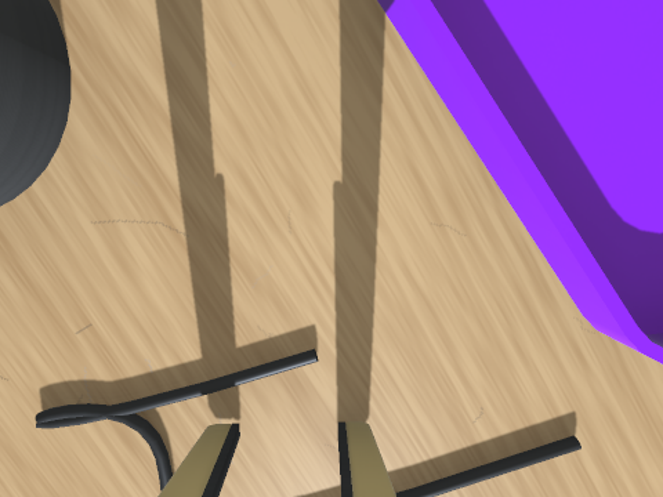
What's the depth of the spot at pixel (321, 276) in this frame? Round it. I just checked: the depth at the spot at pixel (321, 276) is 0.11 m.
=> 0.11 m
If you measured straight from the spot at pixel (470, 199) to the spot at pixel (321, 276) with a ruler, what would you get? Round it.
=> 0.05 m
